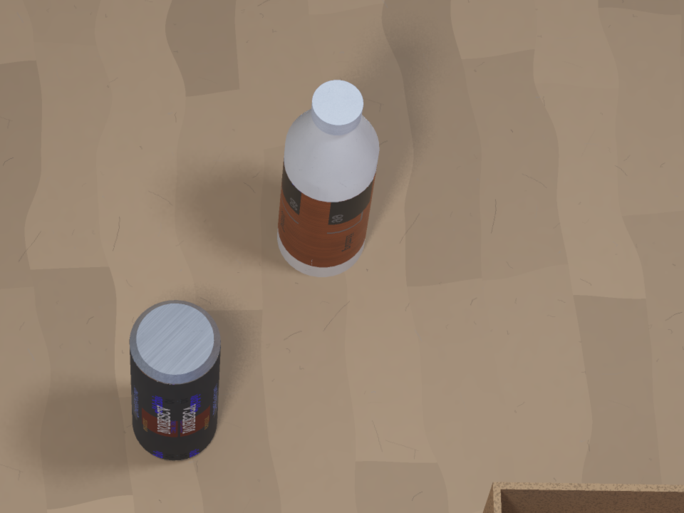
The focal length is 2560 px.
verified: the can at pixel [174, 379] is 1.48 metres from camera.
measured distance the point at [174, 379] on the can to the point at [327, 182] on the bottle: 0.16 metres
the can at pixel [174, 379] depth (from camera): 1.48 metres
